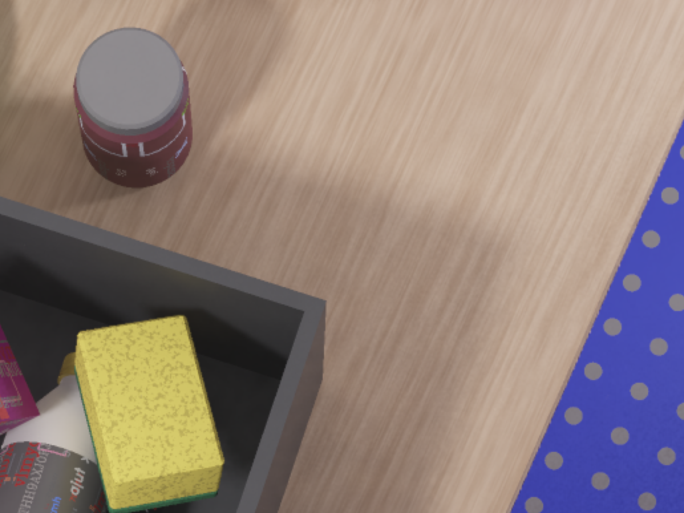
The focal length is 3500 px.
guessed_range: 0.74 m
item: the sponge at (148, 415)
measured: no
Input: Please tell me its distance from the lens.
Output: 1.76 m
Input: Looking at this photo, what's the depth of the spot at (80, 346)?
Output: 1.77 m
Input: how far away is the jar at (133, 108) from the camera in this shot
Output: 1.83 m
